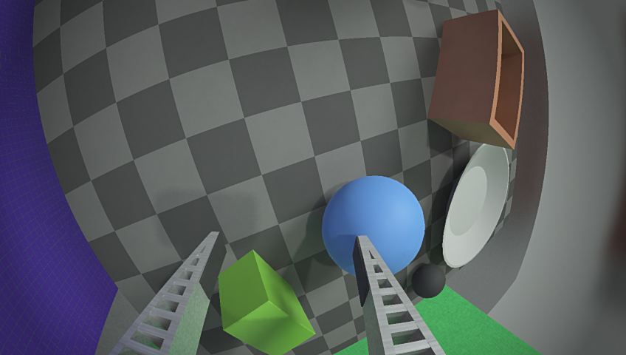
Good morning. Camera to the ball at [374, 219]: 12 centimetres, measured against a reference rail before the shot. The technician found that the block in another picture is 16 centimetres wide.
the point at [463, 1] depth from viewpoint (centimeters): 18.2
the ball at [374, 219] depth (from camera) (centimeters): 12
